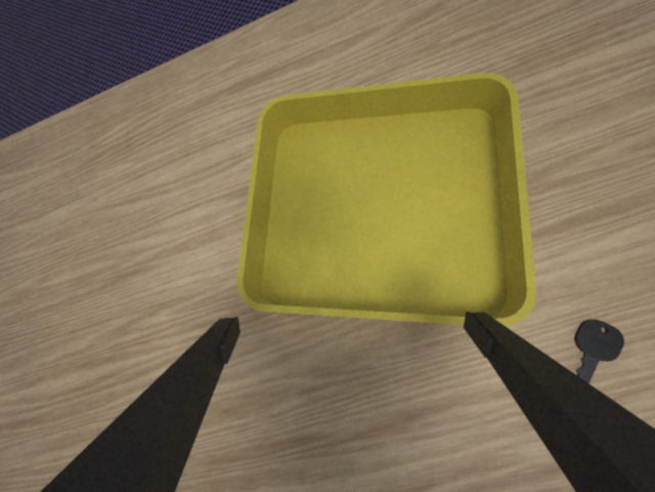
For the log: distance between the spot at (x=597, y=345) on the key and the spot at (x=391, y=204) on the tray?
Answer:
Approx. 17 cm.
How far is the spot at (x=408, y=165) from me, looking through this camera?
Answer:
Approx. 25 cm.
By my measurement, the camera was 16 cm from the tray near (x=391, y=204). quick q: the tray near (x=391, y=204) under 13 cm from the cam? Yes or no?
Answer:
No.
